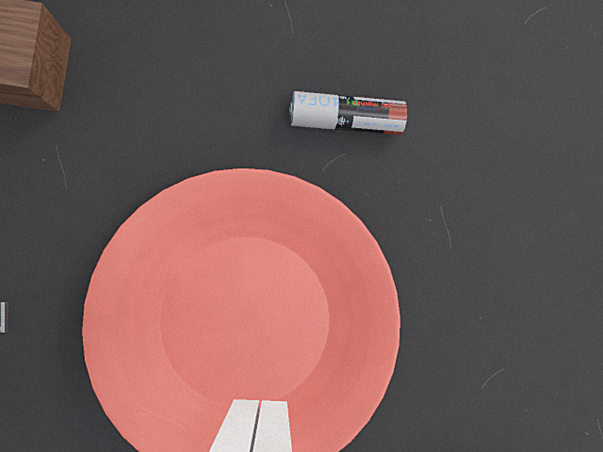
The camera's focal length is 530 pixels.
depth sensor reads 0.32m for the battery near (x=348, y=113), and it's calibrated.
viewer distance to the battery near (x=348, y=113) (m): 0.32
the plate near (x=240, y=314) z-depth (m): 0.32
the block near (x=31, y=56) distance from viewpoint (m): 0.28
